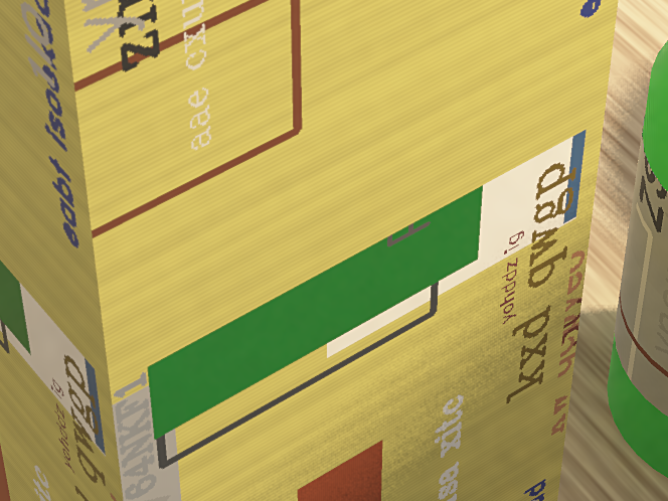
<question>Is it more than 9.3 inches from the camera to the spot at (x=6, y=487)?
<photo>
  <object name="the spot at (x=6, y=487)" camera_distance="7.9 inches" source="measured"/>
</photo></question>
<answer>No</answer>
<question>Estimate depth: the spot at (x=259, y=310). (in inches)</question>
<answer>6.5</answer>
